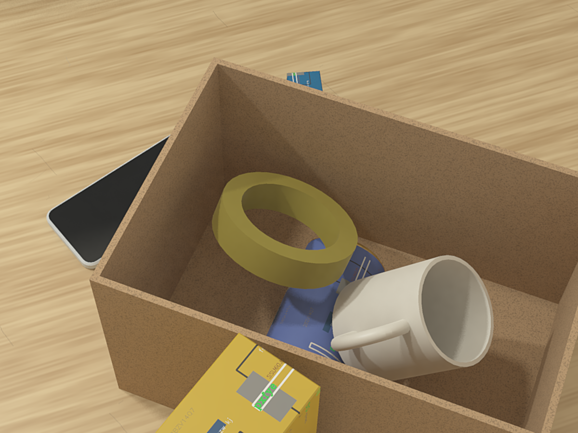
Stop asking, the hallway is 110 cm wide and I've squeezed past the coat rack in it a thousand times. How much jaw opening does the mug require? 7.6 cm.
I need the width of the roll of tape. 10.2 cm.
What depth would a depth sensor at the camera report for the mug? 75.9 cm.
